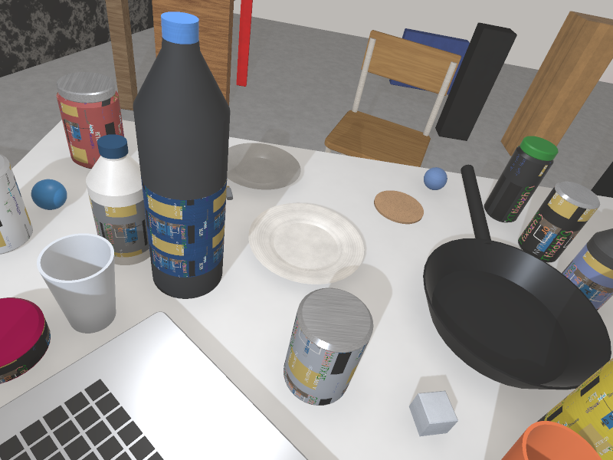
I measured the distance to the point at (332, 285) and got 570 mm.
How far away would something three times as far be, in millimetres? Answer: Going by the figure you gave, it's 1710 mm.
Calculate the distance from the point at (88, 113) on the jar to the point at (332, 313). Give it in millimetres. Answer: Straight line: 470 mm.
